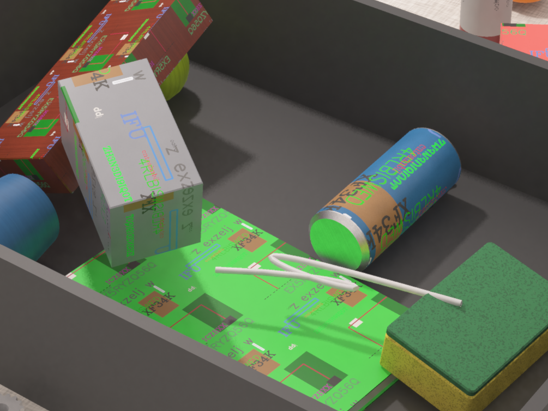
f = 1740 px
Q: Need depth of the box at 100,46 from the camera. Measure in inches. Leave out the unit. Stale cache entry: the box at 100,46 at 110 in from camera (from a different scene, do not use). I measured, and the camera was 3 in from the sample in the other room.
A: 53
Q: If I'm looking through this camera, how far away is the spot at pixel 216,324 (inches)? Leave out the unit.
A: 48
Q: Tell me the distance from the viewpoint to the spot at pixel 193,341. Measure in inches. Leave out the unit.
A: 41
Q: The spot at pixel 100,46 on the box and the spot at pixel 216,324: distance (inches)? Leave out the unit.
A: 10
